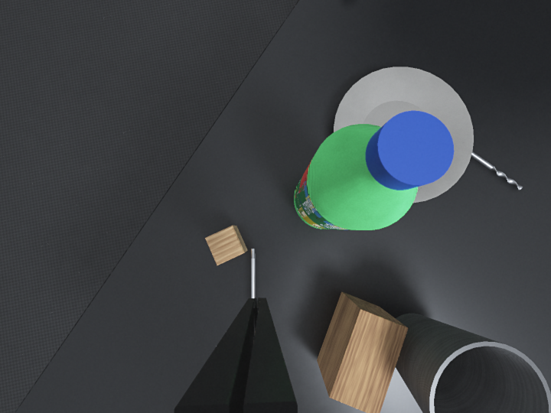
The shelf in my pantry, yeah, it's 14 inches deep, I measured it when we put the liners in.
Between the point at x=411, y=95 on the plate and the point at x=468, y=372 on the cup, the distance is 11 inches.
